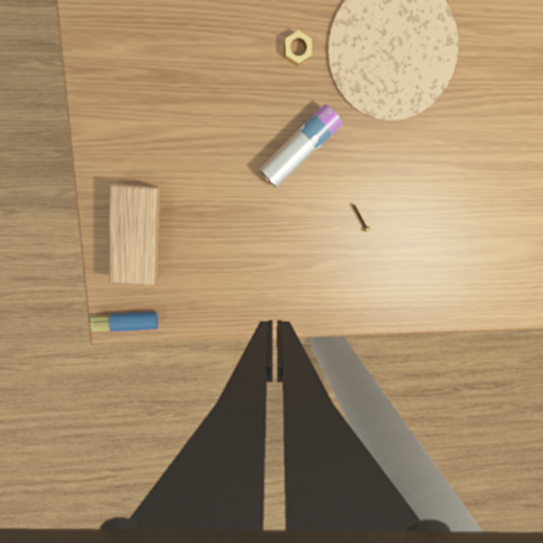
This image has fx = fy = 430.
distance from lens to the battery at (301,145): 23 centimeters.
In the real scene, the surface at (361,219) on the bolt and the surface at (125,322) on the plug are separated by 15 centimeters, point to point.
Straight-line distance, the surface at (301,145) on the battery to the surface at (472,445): 94 centimeters.
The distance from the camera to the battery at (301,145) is 23 centimeters.
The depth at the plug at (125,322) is 25 centimeters.
